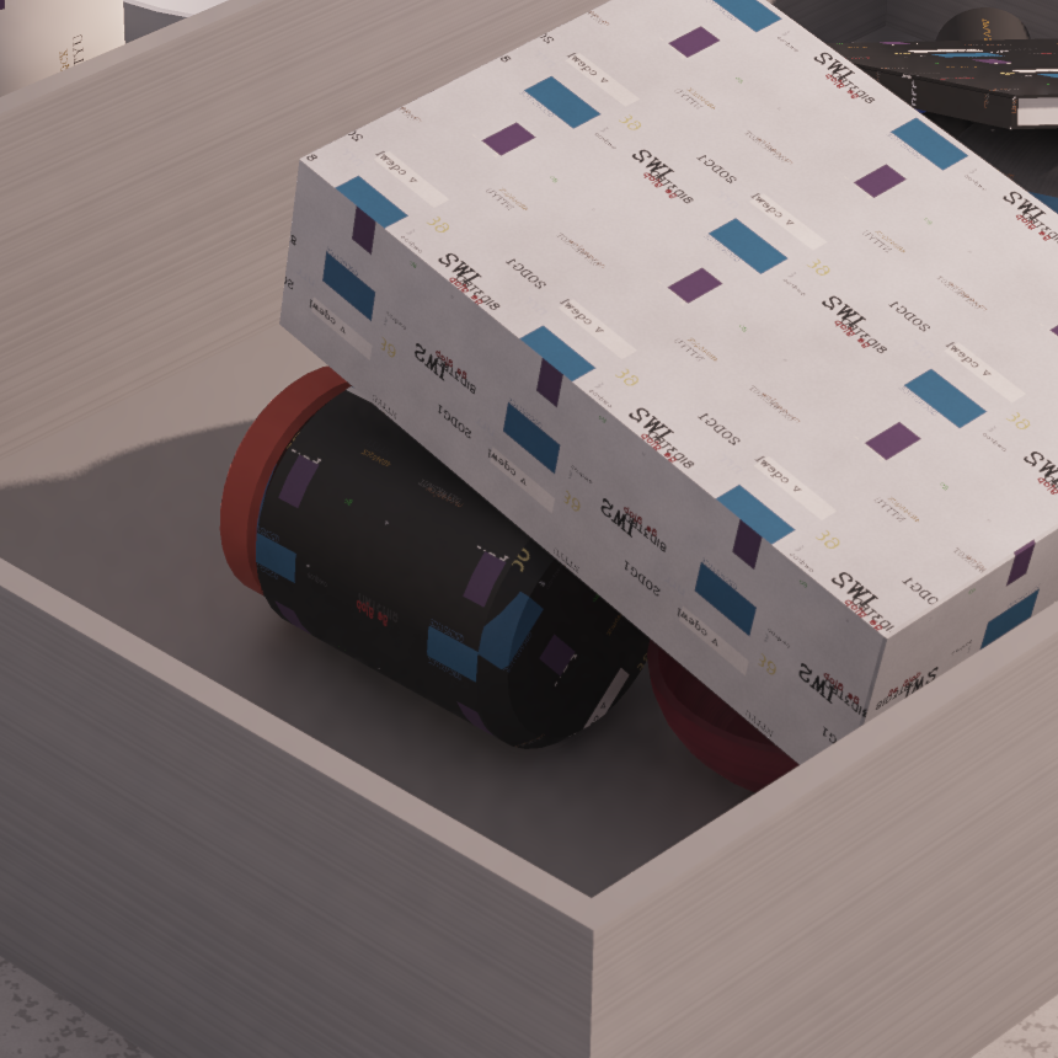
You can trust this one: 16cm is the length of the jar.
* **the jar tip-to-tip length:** 16cm
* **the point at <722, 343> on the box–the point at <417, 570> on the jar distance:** 14cm
